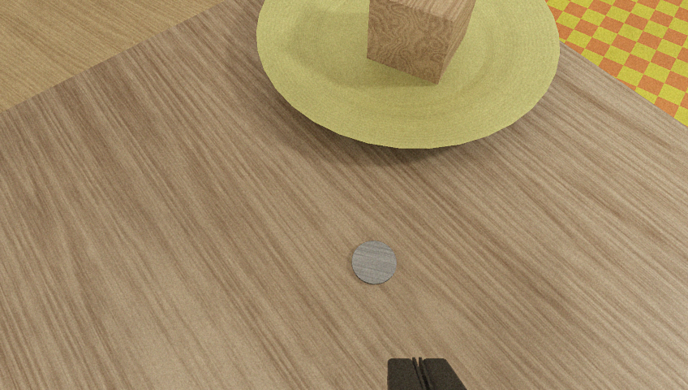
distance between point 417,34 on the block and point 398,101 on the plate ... 39 millimeters
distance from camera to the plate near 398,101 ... 250 millimeters
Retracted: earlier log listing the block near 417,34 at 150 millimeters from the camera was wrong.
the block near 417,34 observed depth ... 231 millimeters
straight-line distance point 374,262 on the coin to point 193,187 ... 107 millimeters
